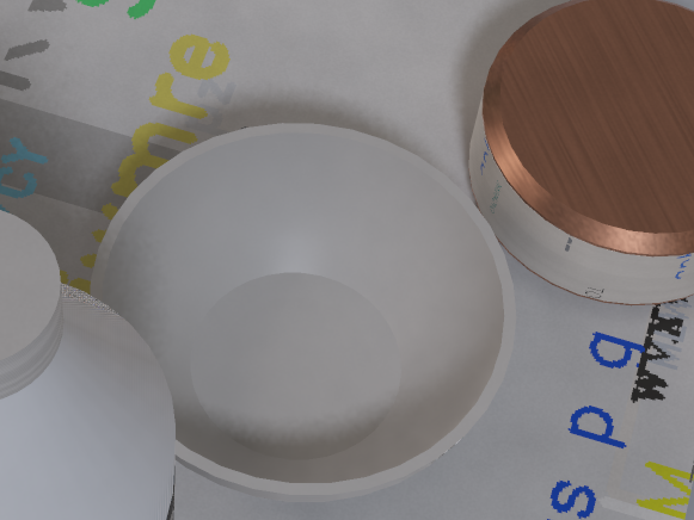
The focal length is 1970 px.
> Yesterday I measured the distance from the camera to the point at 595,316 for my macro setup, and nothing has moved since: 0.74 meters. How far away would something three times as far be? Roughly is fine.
2.22 meters
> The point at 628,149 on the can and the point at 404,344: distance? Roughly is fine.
0.11 meters
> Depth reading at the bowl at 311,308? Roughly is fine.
0.72 meters
